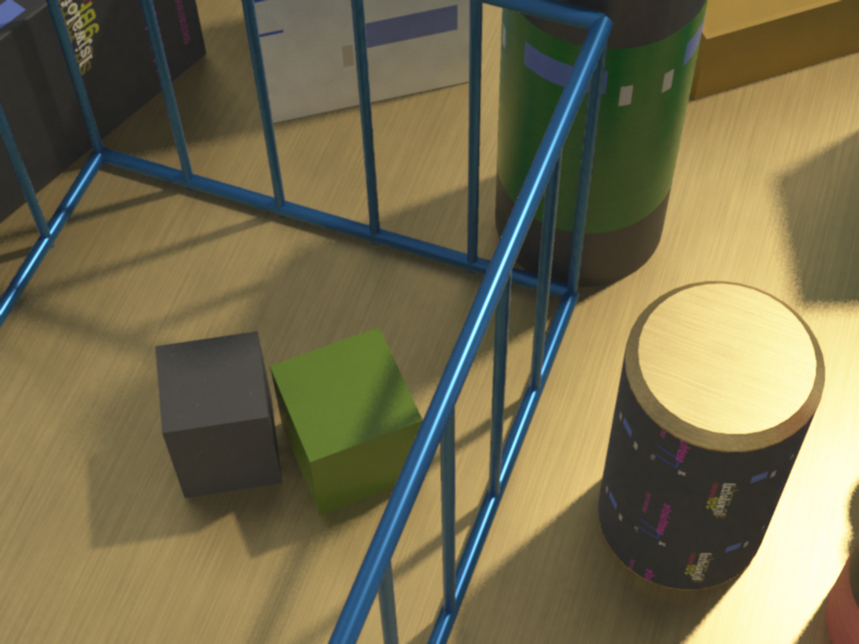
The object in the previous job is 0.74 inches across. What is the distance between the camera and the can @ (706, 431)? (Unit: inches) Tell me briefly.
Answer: Roughly 18.8 inches from the viewpoint.
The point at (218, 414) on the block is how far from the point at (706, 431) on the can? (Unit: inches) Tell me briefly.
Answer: Straight line: 7.4 inches.
